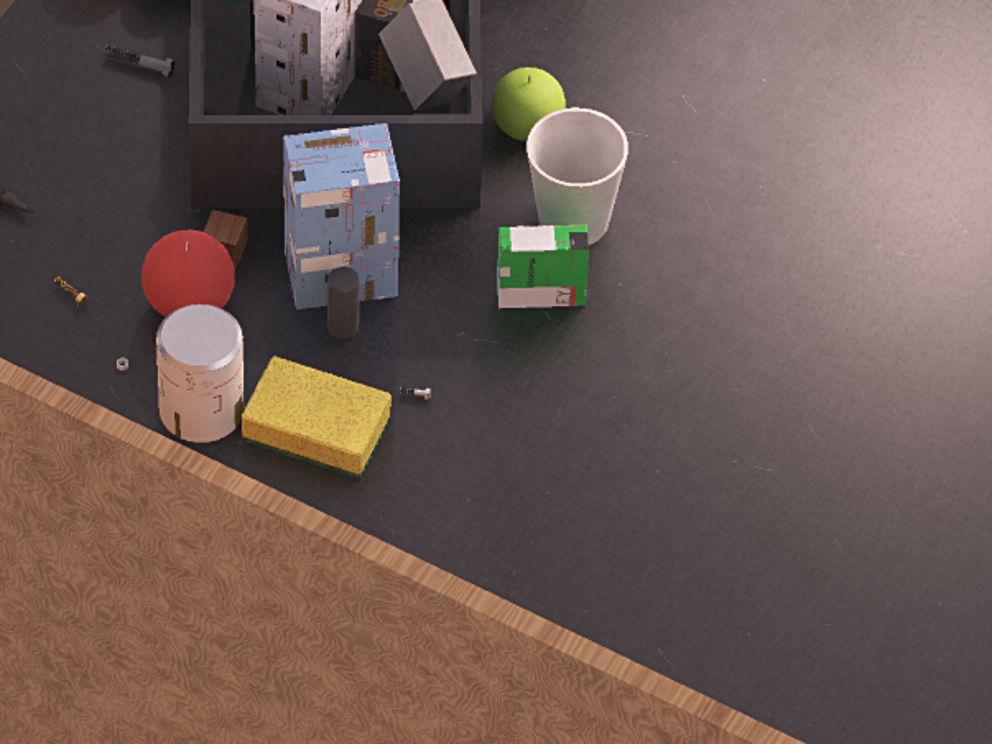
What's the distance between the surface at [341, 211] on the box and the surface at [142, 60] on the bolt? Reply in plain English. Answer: They're about 1.1 ft apart.
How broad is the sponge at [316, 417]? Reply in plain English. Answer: I'd say 0.3 ft.
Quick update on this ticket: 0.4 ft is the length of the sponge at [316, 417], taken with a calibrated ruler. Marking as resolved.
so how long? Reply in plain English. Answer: 0.4 ft.
